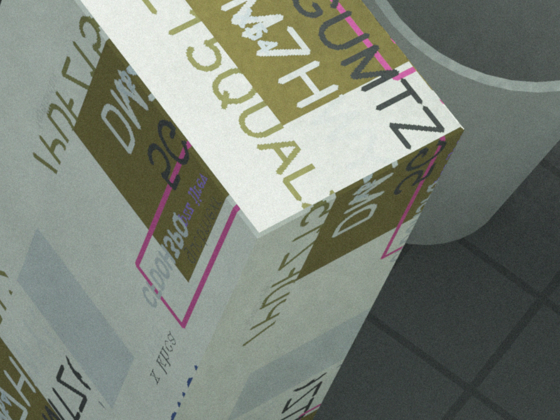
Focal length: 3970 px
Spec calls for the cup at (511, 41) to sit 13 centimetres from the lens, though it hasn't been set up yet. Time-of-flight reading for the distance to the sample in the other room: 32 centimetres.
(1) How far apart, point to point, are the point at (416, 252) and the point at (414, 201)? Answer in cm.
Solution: 15.6 centimetres
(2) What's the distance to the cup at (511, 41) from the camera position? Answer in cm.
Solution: 105.9 centimetres
